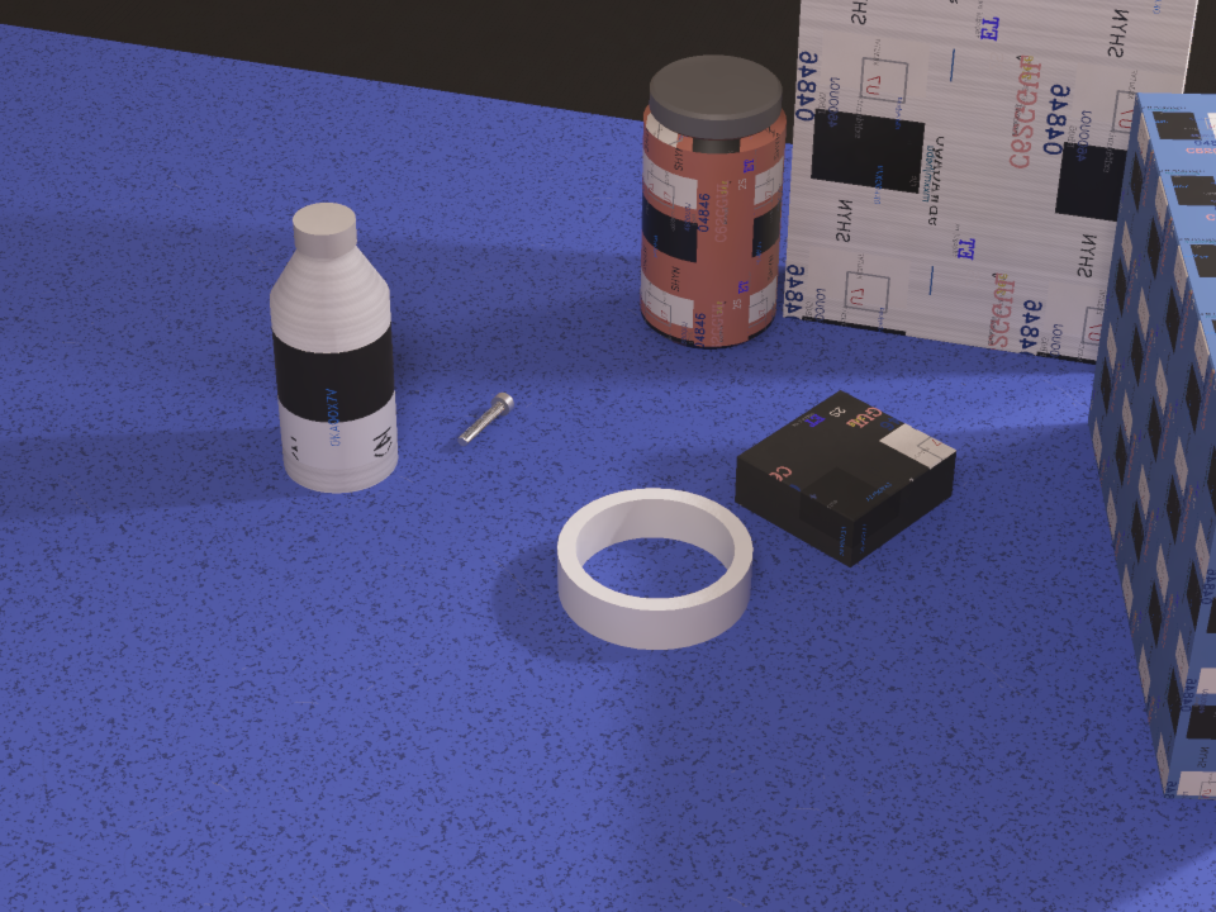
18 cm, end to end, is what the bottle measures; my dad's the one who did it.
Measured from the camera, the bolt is 159.2 cm away.
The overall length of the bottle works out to 18 cm.
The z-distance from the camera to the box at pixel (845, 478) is 149.3 cm.
